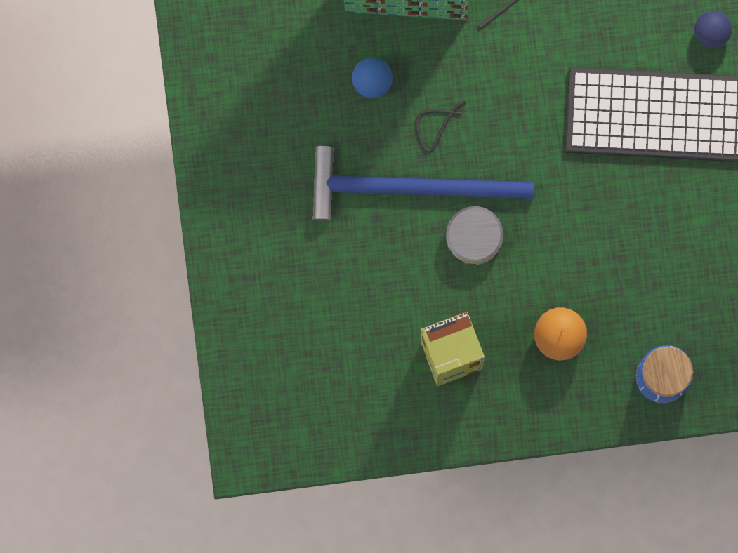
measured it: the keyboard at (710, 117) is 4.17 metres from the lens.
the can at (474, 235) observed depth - 4.13 metres
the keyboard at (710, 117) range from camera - 4.17 metres
